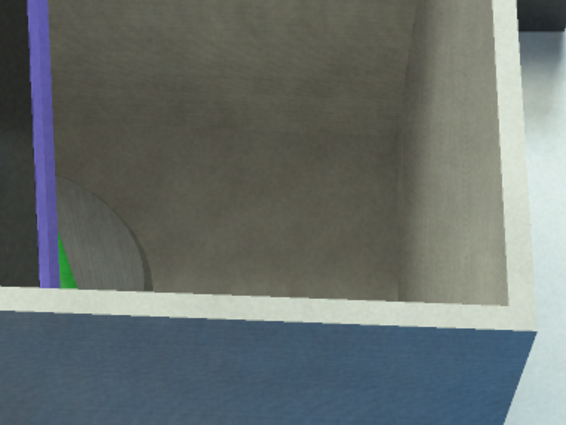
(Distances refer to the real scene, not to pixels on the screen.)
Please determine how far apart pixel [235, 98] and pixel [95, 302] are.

About 277 millimeters, straight-line.

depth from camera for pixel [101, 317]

Looks like 266 millimeters.

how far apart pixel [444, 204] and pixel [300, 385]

Just about 106 millimeters.

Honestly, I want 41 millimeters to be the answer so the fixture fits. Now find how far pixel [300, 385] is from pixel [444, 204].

About 106 millimeters, straight-line.

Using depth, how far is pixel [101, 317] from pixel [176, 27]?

Just about 251 millimeters.

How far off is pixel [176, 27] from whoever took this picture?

Looks like 503 millimeters.

